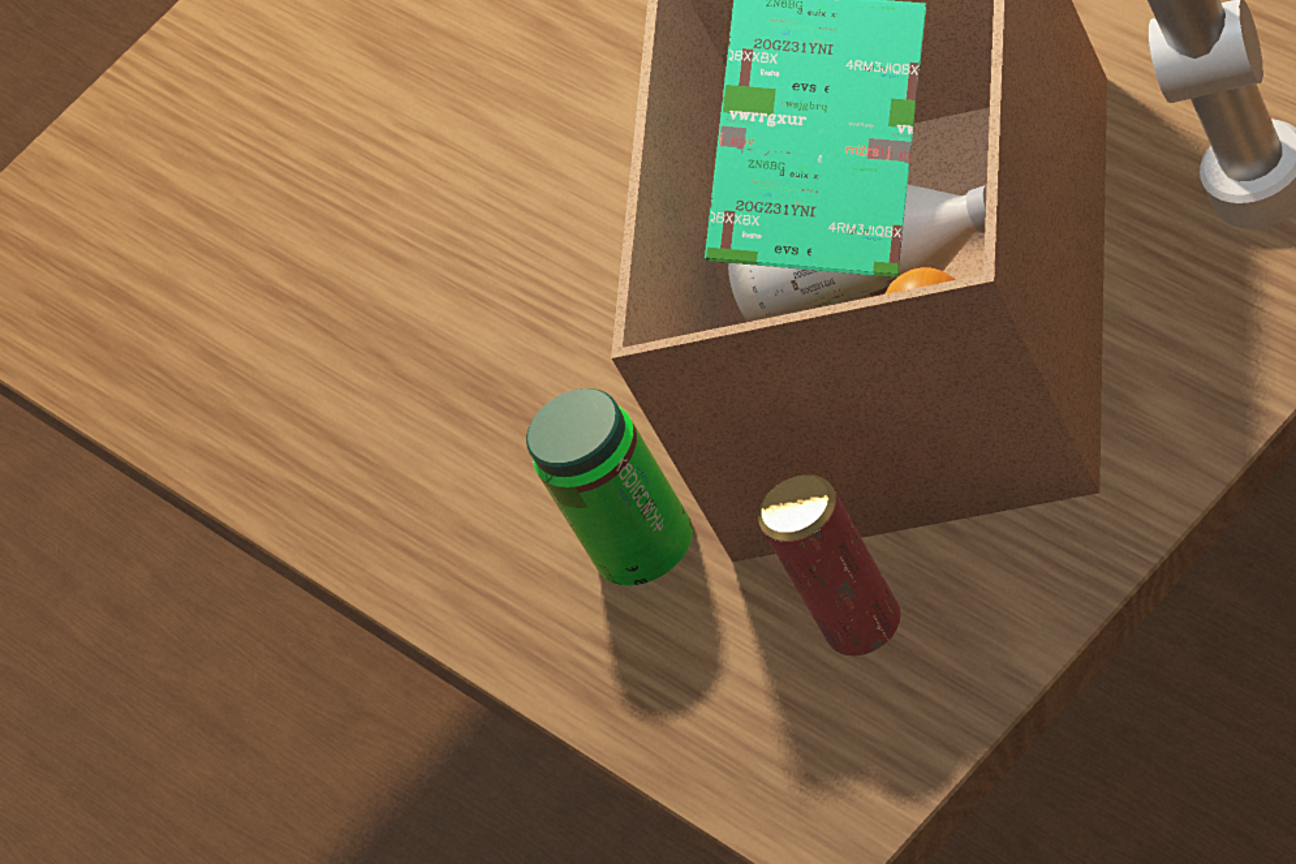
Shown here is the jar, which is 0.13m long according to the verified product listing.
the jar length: 0.13m
